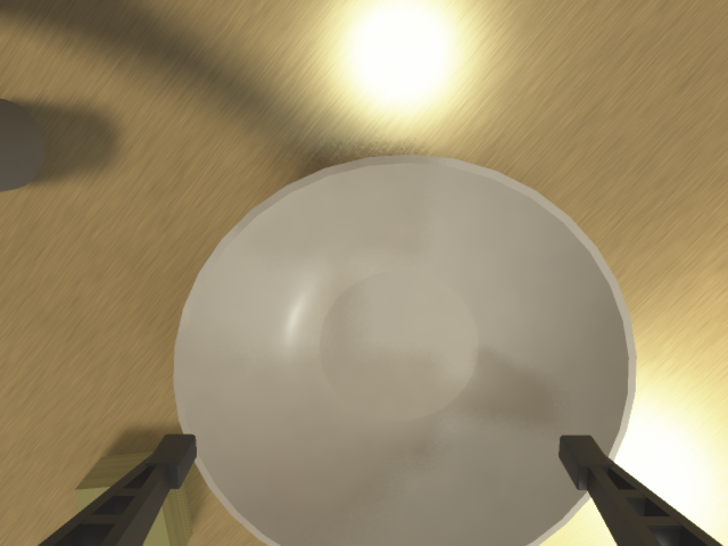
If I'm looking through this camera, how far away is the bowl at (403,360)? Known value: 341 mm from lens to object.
341 mm
